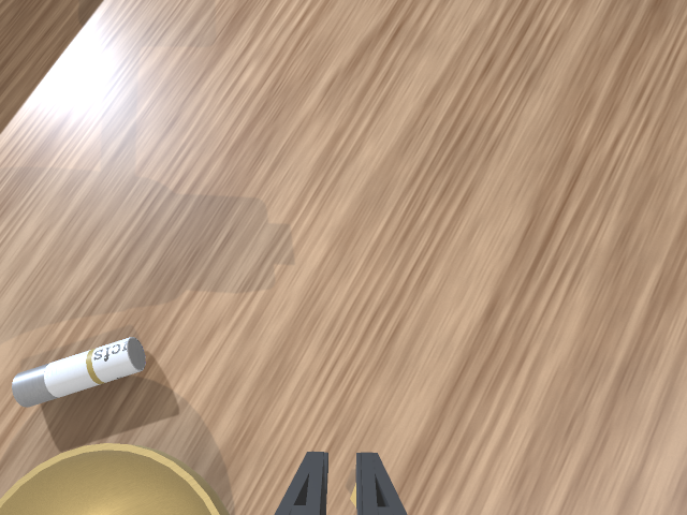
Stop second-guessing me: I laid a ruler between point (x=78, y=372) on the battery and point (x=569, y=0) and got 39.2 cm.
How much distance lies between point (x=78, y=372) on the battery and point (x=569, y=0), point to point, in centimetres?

39.2 cm

